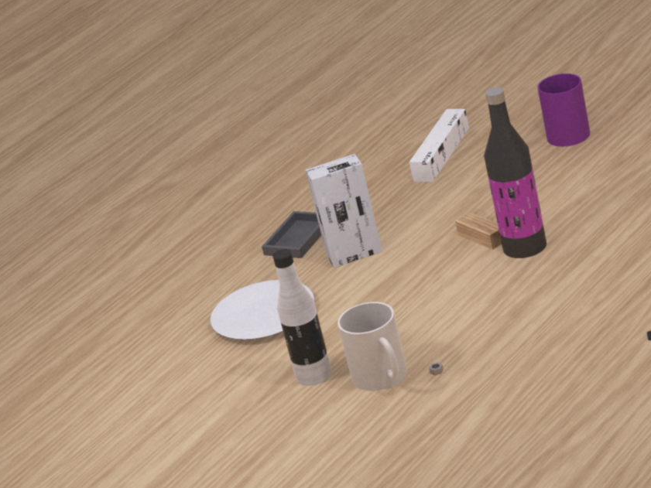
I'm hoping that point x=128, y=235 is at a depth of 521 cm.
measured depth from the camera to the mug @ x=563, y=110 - 378 cm
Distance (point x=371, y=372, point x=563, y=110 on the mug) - 79 cm
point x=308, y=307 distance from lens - 325 cm
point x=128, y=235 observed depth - 389 cm
